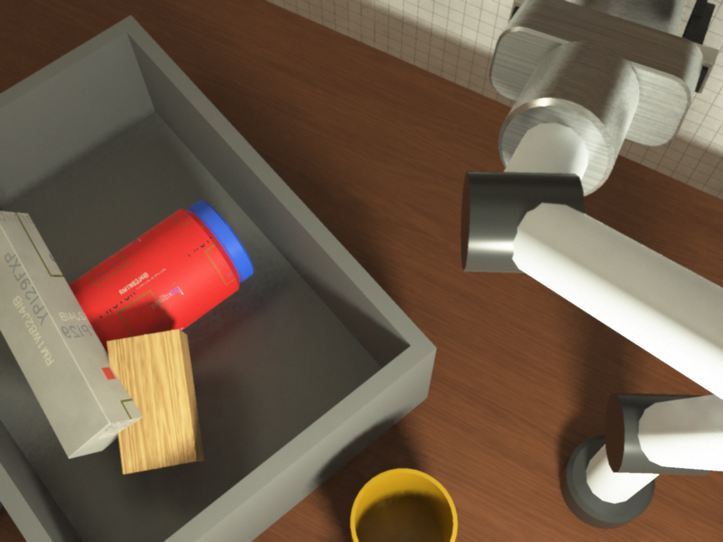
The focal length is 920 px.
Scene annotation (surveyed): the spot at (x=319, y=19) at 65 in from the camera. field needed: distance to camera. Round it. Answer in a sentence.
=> The distance from the camera to the spot at (x=319, y=19) is 65 in.
